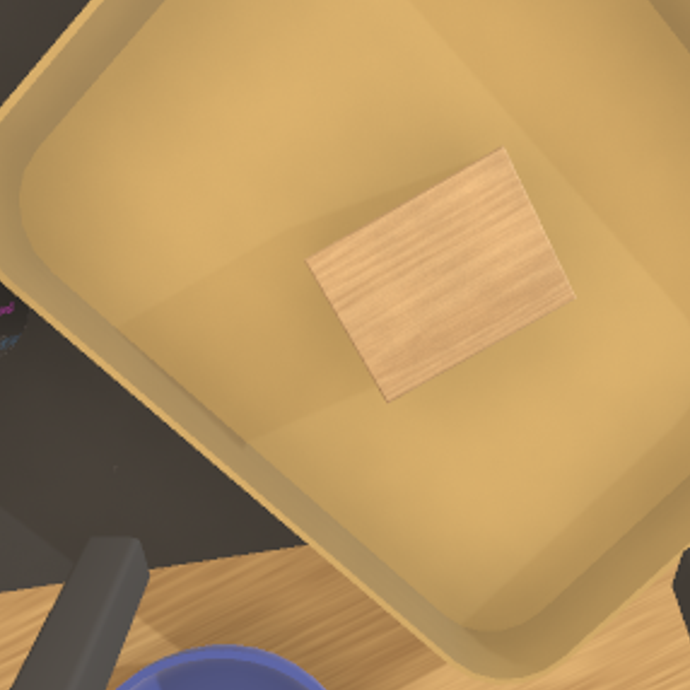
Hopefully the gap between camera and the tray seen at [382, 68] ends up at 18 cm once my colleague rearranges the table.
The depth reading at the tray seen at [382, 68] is 23.3 cm.
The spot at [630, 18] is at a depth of 22.9 cm.
